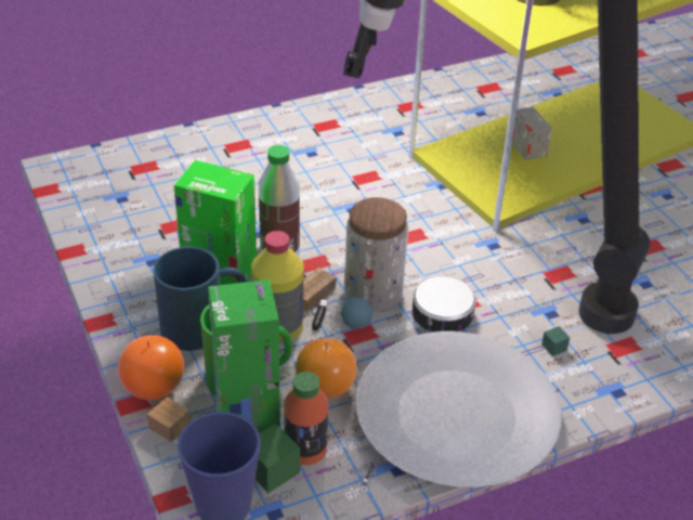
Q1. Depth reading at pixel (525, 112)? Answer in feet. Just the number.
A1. 5.8

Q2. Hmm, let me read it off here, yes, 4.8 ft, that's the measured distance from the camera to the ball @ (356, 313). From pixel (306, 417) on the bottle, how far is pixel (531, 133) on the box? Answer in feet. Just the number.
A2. 2.3

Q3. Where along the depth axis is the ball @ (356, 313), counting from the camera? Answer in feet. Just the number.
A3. 4.8

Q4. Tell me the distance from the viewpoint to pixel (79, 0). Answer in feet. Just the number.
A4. 11.3

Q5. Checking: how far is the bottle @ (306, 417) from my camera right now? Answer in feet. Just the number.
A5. 4.1

